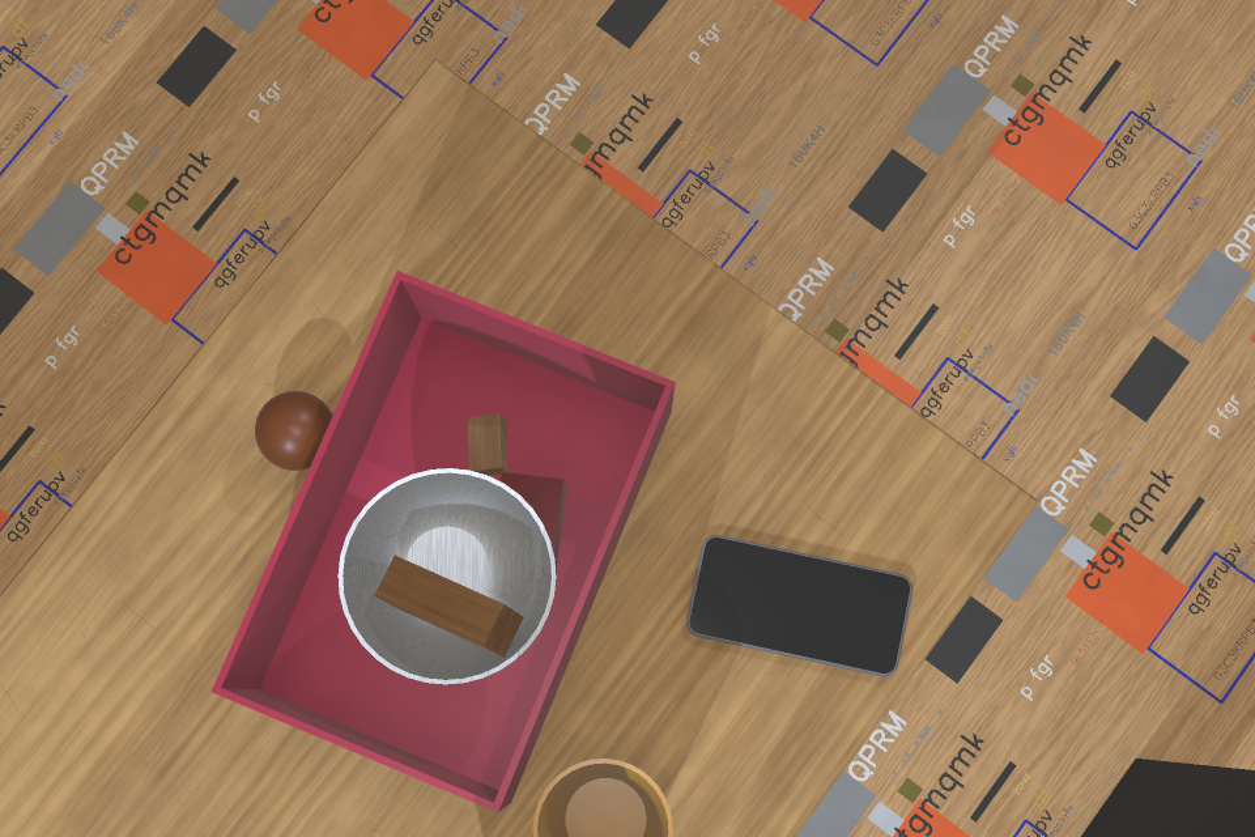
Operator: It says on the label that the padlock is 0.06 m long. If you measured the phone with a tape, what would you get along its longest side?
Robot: About 0.15 m
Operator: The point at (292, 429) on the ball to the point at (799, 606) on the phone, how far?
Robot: About 0.38 m
